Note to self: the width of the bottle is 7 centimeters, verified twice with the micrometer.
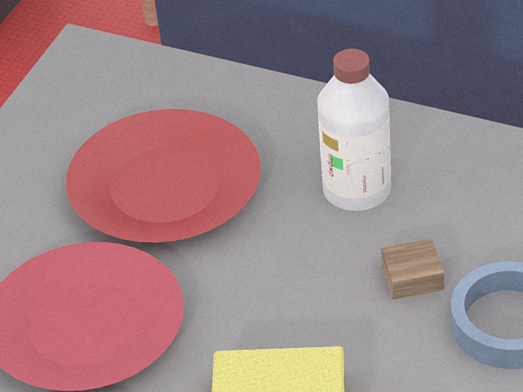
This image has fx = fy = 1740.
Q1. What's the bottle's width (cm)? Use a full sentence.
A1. For the bottle, the width is 7 centimeters.

